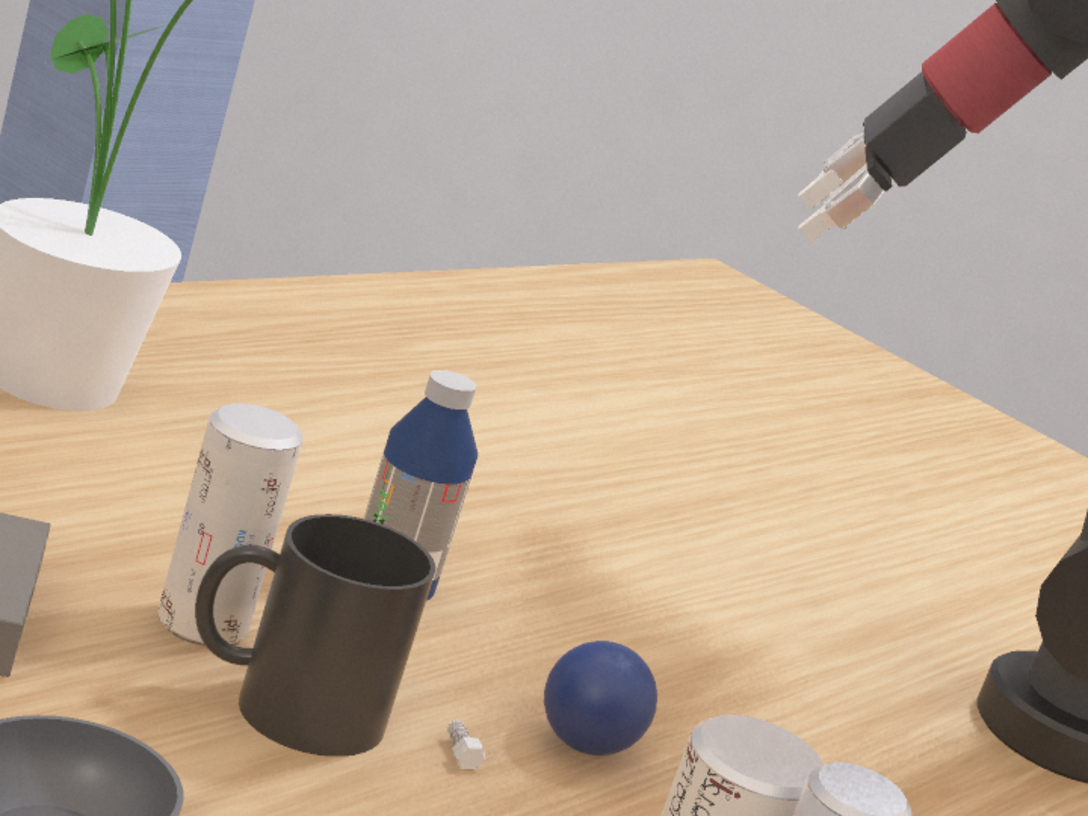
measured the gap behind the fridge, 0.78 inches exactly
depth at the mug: 43 inches.
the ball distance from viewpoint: 47 inches.
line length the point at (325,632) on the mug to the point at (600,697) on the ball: 7 inches.
